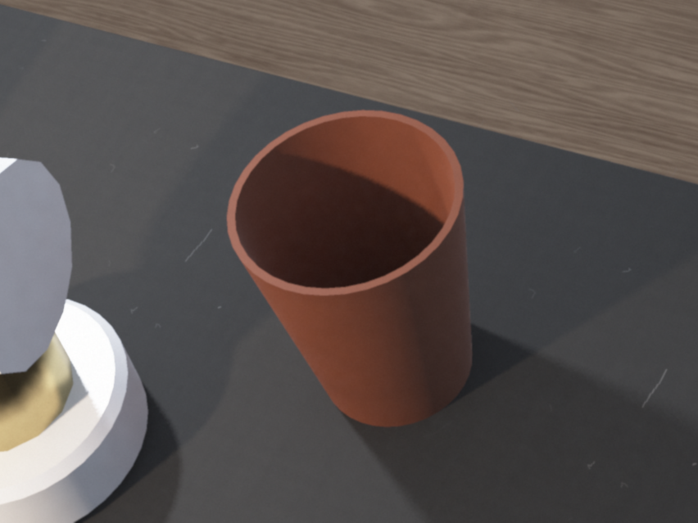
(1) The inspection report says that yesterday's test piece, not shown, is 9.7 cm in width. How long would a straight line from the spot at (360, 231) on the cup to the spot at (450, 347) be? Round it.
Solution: 6 cm.
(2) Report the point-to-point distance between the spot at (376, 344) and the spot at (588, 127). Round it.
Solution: 140 cm.
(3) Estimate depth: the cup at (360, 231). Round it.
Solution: 72 cm.
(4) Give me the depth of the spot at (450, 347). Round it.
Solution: 69 cm.
